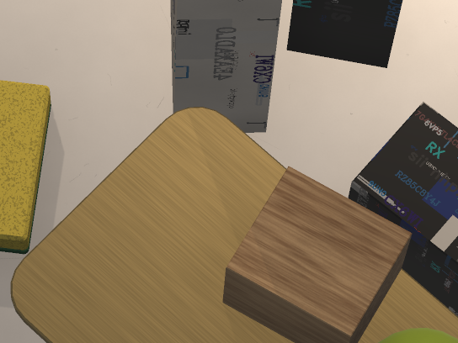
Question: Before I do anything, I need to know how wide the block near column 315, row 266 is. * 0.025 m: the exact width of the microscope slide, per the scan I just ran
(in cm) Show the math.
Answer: Distance from the camera: about 123.3 cm
Endpoints: (249, 229), (380, 303)
Size in pixels = sqrt((380 - 249)^2 + (303 - 229)^2) = 150 px
Focal length: about 2420 px
Physical size = distance from the camera * size in pixels / focal length = 123.3 * 150 / 2420 = 7.6 cm
